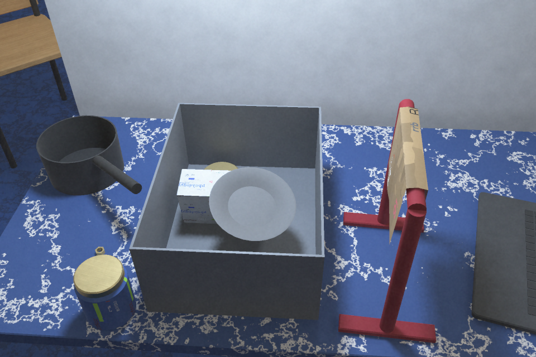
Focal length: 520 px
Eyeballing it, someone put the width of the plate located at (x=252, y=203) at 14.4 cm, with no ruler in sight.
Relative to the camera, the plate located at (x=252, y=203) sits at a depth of 96.9 cm.
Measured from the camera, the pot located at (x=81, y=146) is 124.5 cm away.
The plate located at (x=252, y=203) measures 15.8 cm across.
